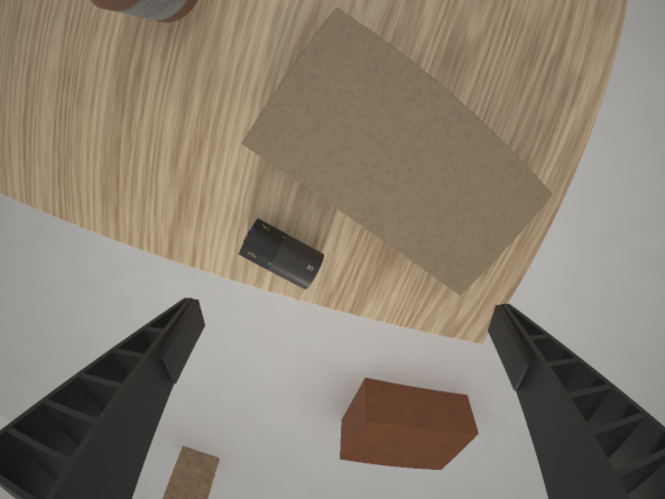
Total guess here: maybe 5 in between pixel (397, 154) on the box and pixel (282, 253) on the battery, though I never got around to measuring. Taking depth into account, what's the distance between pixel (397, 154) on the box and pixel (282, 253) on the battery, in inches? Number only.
4.4
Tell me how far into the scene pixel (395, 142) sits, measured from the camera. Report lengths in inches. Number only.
8
